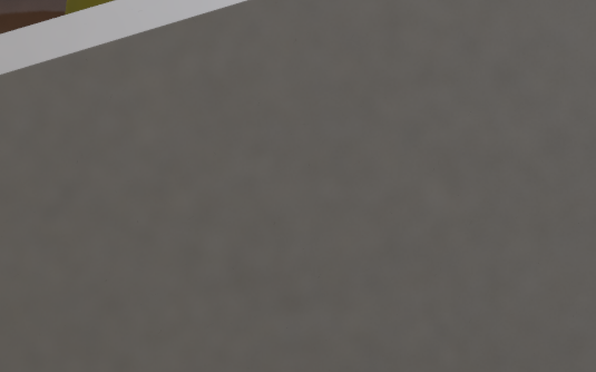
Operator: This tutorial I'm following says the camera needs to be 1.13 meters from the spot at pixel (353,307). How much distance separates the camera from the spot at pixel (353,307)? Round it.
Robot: 0.82 meters
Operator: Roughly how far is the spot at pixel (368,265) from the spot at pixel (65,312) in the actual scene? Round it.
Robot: 0.14 meters
